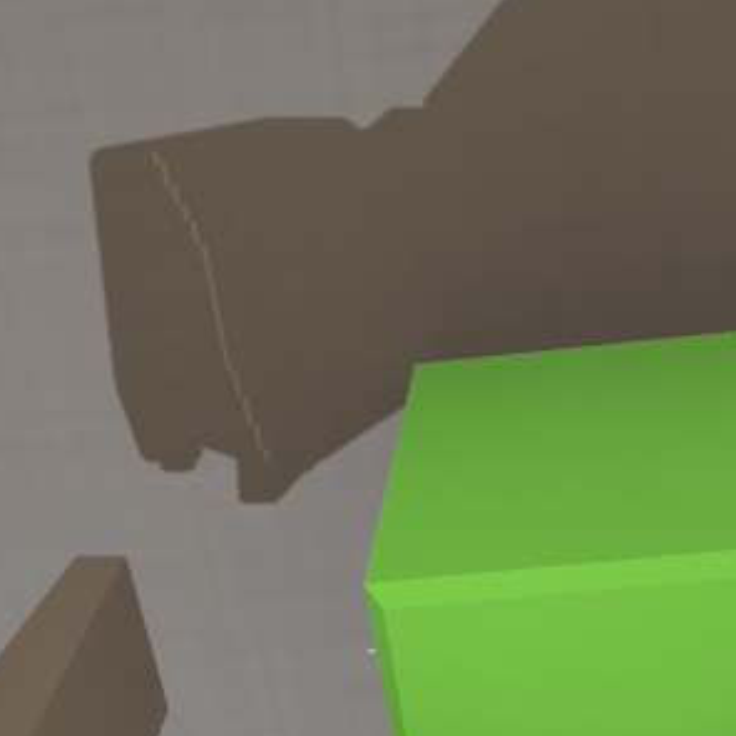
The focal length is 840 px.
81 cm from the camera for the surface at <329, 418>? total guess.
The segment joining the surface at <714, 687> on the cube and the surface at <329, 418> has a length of 6.3 cm.
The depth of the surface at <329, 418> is 11.1 cm.
